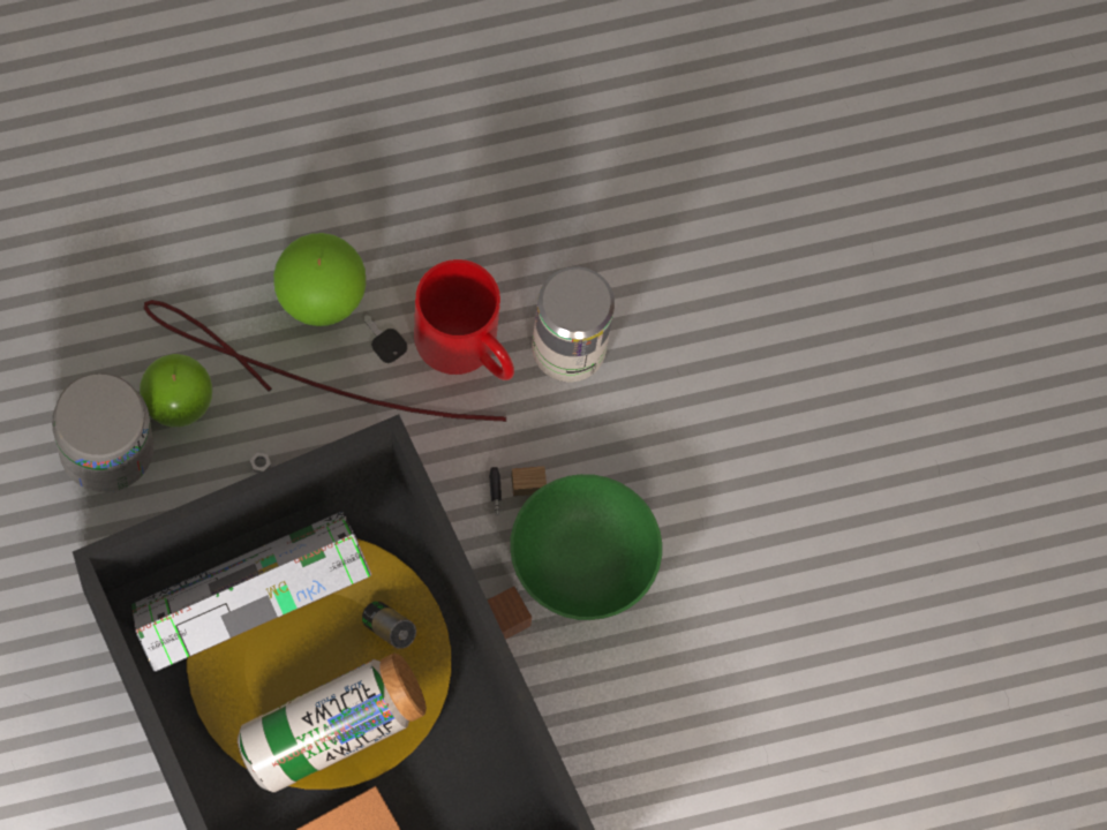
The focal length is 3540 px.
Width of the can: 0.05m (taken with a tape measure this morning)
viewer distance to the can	2.36m.
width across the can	0.05m.
